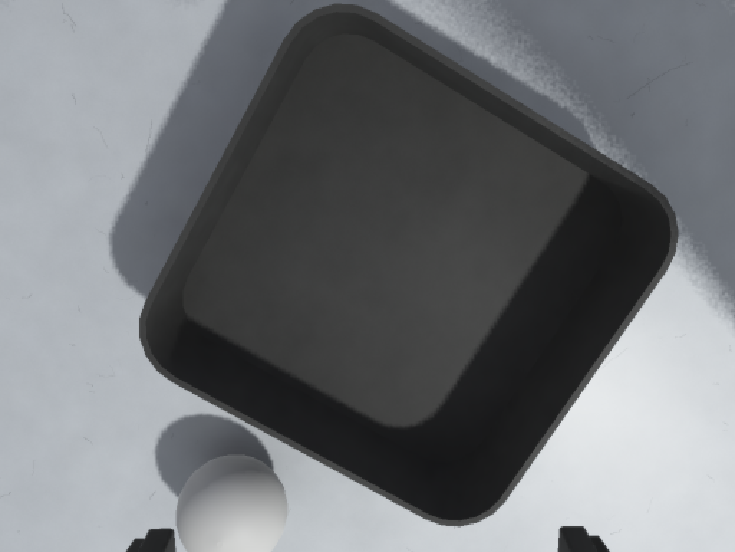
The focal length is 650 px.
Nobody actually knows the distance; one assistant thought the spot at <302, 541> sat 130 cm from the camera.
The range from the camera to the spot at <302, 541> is 43.8 cm.
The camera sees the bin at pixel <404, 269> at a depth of 39.5 cm.
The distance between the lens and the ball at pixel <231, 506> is 36.7 cm.
